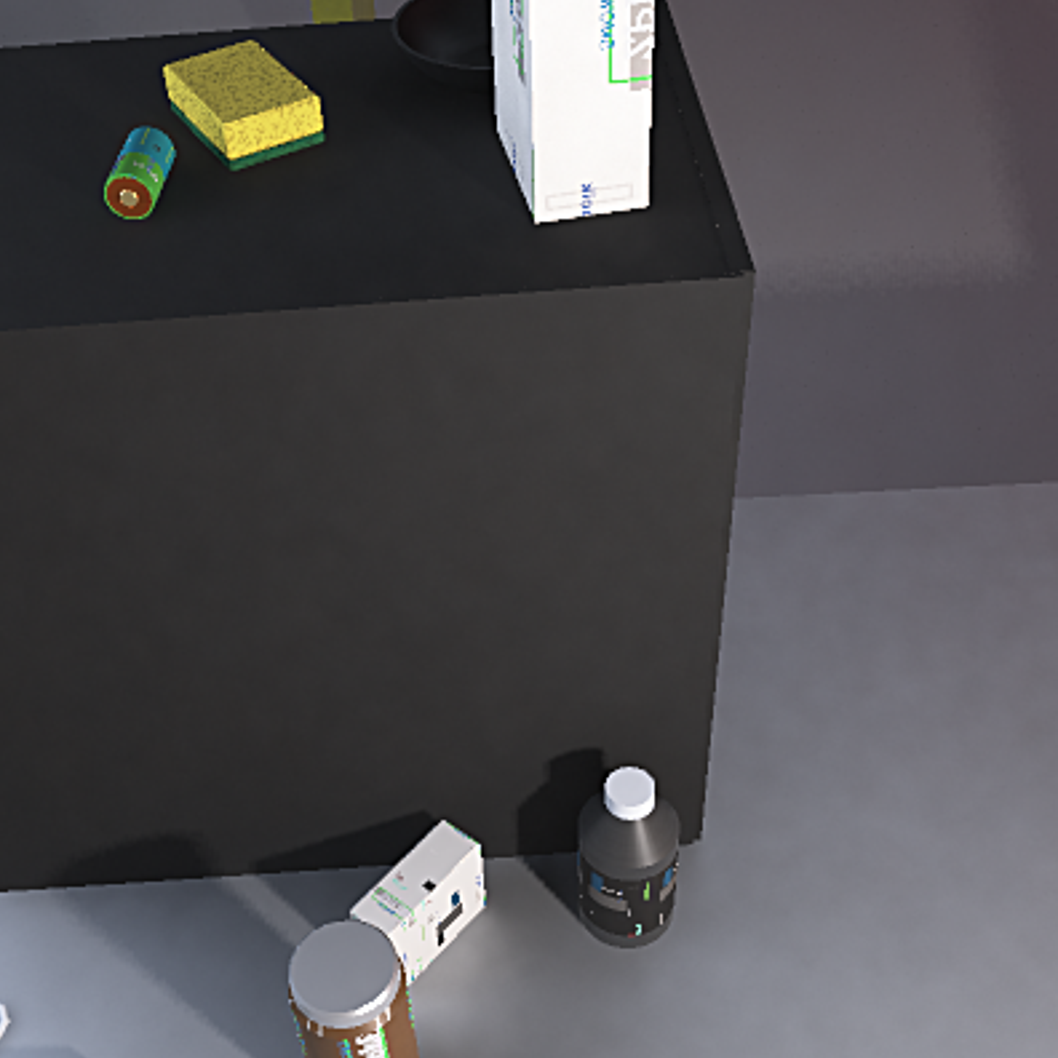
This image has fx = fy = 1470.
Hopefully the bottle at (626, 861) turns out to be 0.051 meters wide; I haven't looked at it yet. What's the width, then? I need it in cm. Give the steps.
Depth ≈ 91.3 cm
Opposite edges: (578, 857), (677, 857)
Apparent span = 677 − 578 = 99 px
Physical span = depth × apparent span / focal length = 91.3 × 99 / 1470 = 6.1 cm
